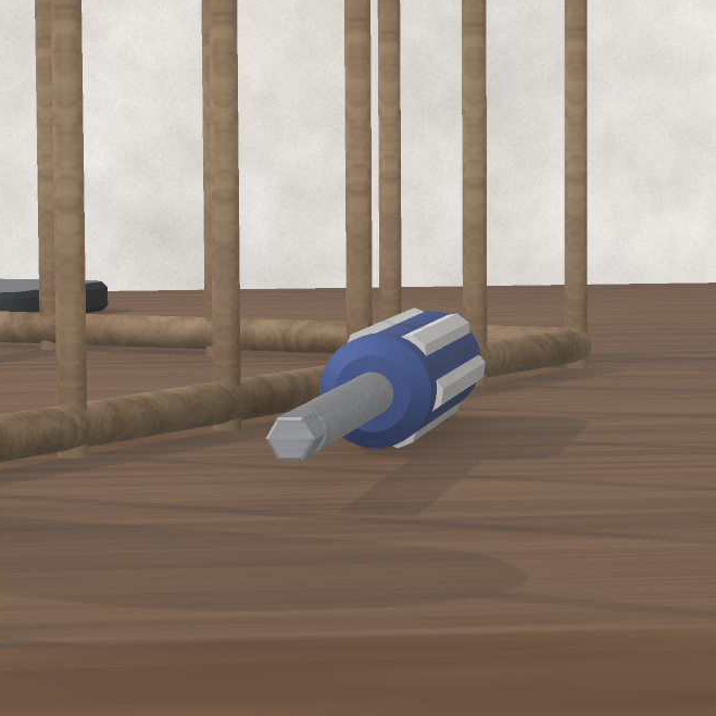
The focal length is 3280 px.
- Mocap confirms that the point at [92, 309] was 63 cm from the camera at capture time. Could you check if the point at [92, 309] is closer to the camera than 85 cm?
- yes
